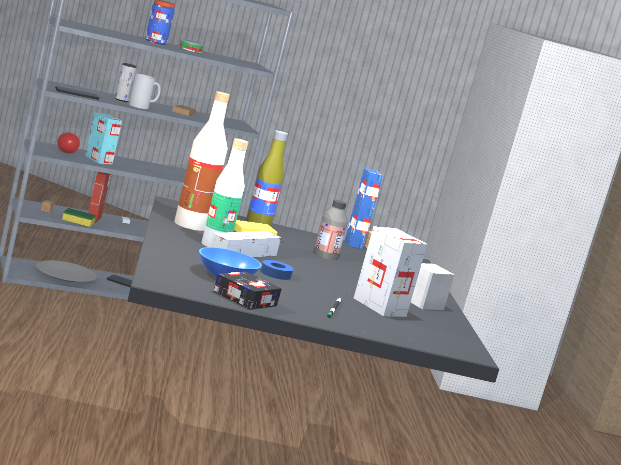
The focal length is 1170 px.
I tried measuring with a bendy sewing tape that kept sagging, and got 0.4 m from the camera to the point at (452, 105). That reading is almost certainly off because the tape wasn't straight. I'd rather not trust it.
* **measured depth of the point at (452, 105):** 4.9 m
